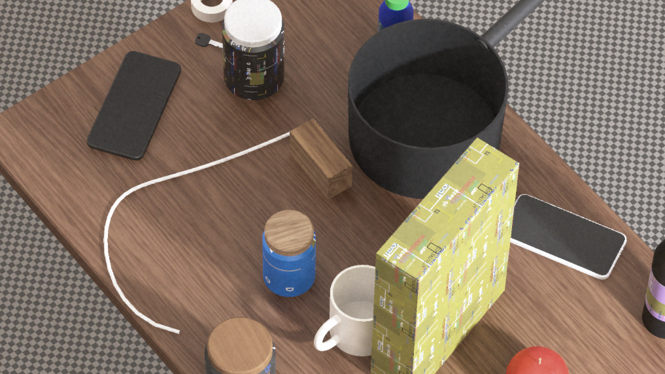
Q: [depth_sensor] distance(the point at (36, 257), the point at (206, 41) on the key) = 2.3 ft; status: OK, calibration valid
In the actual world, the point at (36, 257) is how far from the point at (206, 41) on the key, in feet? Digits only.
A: 2.3
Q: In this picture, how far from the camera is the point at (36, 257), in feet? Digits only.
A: 11.8
